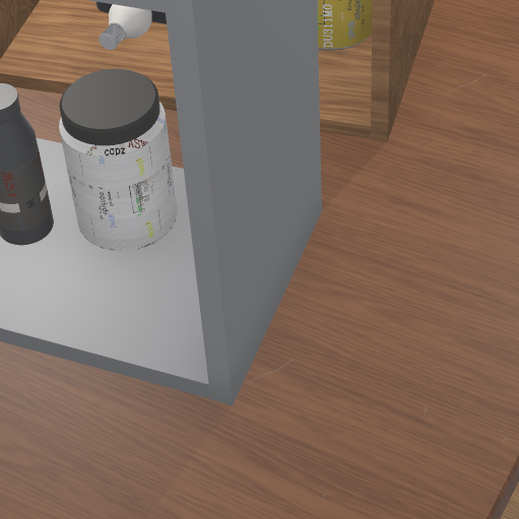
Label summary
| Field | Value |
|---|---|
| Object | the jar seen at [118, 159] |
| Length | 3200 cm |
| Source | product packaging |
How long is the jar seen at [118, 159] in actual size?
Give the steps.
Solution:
3200 cm can't be right, so I'll go by the picture.
Depth ≈ 94.9 cm
Edge pixels: (103, 70), (133, 249)
Size in the image = √((133 - 103)² + (249 - 70)²) = 181 px
Focal length ≈ 1340 px
Real size = depth × size in the image / focal length = 94.9 × 181 / 1340 = 12.8 cm
